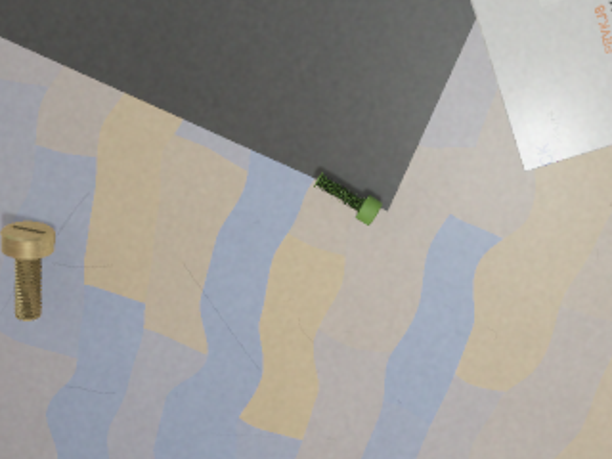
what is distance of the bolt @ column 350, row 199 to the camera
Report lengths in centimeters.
about 34.2 centimetres
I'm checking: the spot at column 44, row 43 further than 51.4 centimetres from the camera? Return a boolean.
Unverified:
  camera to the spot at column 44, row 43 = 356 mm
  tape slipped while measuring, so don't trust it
false
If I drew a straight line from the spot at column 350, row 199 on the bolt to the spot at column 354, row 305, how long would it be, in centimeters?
about 5.7 centimetres
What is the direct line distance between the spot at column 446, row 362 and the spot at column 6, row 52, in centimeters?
about 24.7 centimetres
